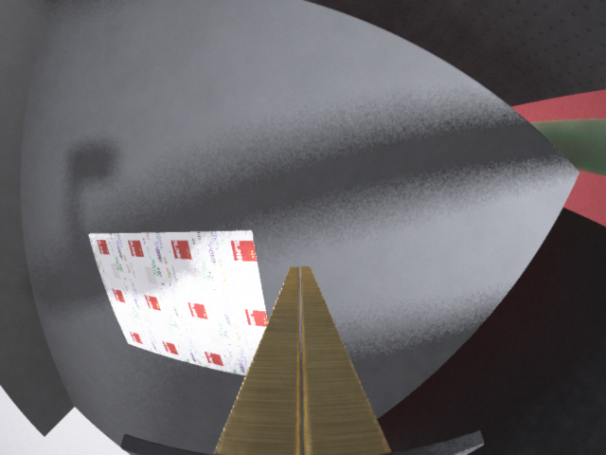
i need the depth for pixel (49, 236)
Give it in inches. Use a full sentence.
Pixel (49, 236) sits 15.1 inches from the camera.
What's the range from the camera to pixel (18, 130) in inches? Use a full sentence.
Seen from the camera, pixel (18, 130) lies at a depth of 12.7 inches.
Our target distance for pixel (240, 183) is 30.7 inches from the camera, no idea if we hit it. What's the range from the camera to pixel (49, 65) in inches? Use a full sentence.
Relative to the camera, pixel (49, 65) sits at a depth of 10.7 inches.
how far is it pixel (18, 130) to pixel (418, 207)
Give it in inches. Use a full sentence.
Measured in 3D, the distance from pixel (18, 130) to pixel (418, 207) is 28.7 inches.
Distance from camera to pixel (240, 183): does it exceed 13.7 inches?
No
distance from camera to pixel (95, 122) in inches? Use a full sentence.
The camera sees pixel (95, 122) at a depth of 10.9 inches.
